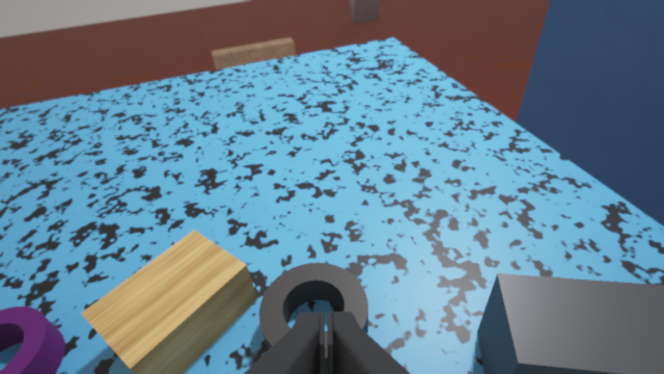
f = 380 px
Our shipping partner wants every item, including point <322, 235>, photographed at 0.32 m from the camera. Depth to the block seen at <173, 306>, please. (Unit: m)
0.18 m

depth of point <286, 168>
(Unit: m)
0.32 m

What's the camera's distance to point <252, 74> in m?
0.48 m

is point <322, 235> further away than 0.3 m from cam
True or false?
false

